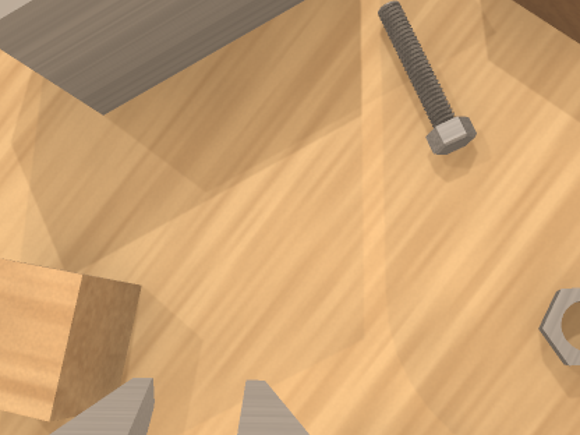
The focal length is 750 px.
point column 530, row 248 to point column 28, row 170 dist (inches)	5
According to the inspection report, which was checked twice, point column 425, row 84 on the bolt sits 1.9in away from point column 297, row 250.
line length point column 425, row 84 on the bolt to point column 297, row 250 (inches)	1.9
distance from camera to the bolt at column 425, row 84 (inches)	6.7
